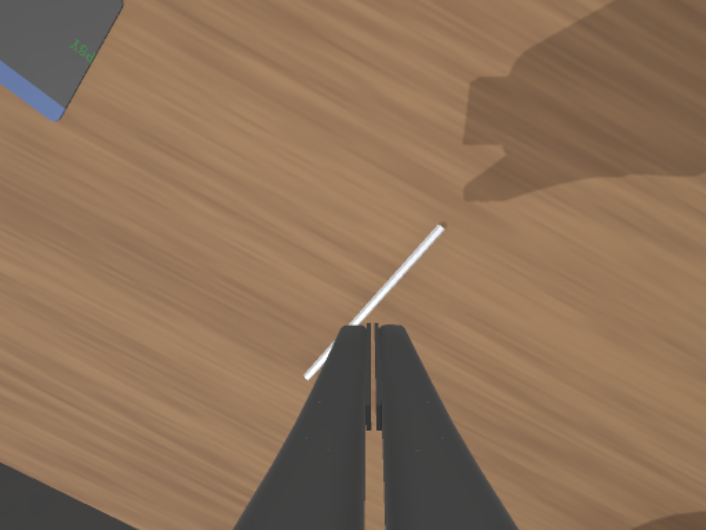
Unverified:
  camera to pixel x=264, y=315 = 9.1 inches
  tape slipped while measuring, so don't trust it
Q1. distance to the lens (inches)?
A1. about 7.3 inches

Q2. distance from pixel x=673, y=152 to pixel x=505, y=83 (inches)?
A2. about 2.6 inches

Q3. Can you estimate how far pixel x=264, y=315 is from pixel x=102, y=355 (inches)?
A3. about 3 inches

